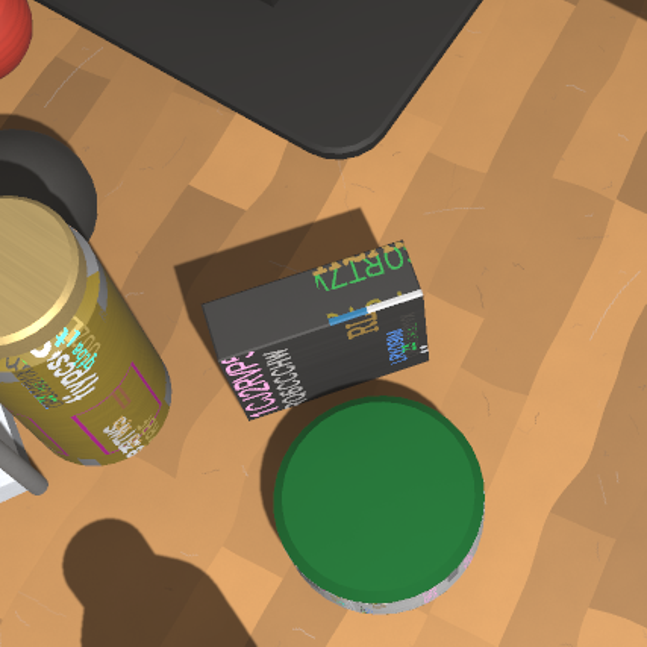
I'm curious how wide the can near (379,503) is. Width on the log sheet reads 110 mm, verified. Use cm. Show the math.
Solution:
Physical size ≈ 11.0 cm (from the question)
No estimate is needed, so the answer is 11.0 cm.
